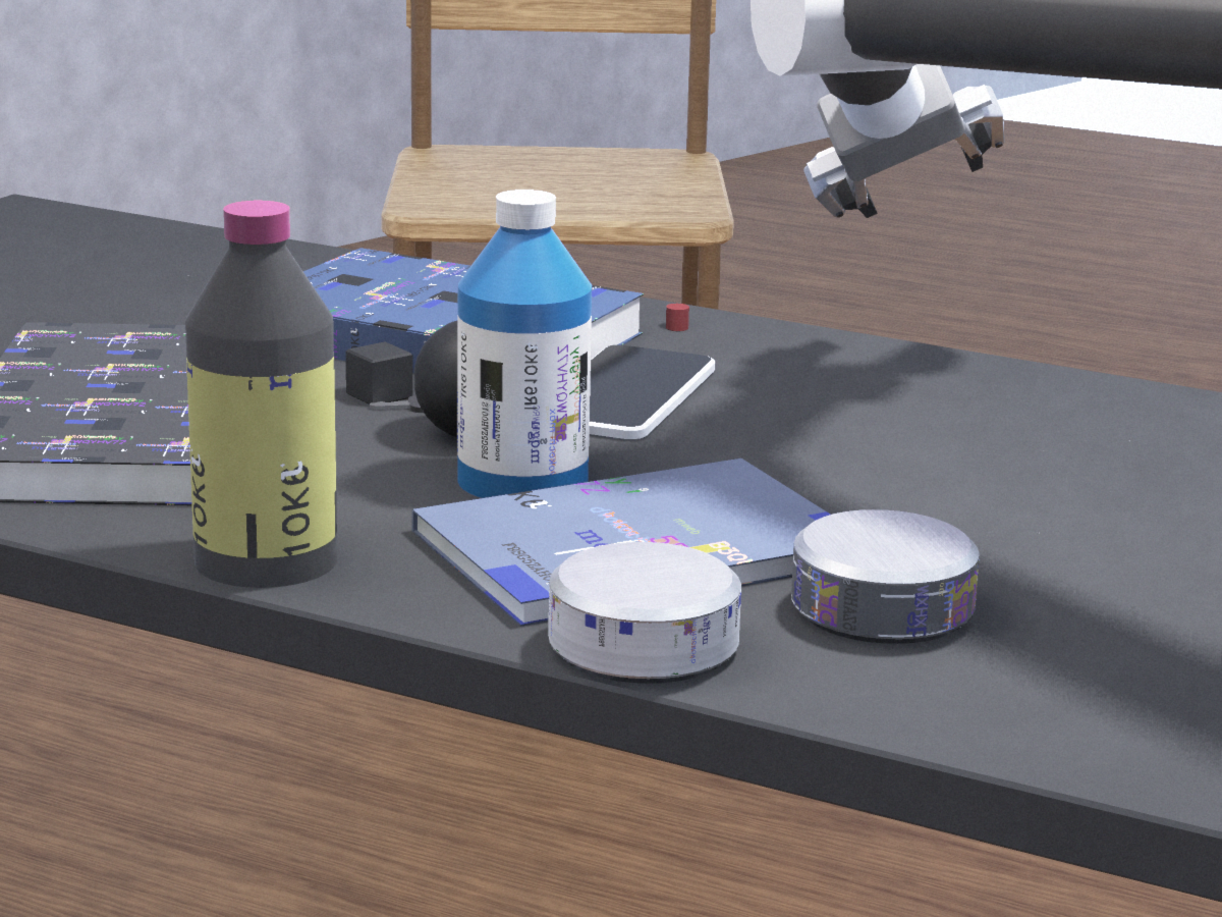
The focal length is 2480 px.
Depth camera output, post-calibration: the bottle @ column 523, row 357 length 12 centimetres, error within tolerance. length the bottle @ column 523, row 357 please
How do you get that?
True size = 12.0 cm (your figure)
There's nothing to calculate: the length is 12.0 cm.
